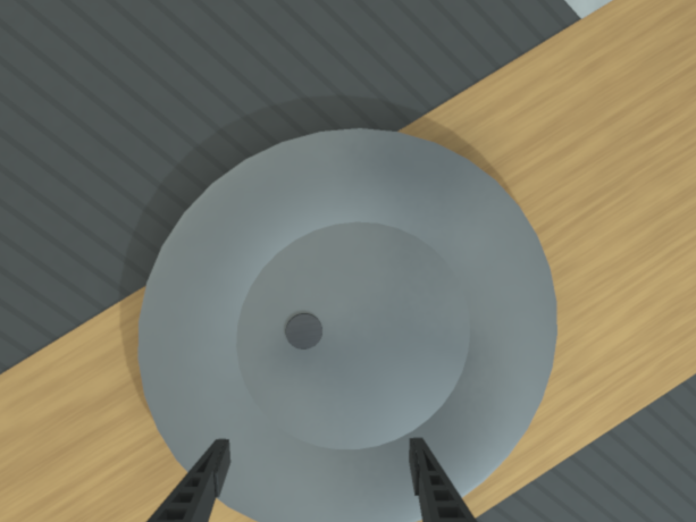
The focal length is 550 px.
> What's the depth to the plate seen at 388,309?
356 millimetres.
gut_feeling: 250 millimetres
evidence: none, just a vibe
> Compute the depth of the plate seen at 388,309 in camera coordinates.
356 millimetres.
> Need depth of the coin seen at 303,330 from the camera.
348 millimetres.
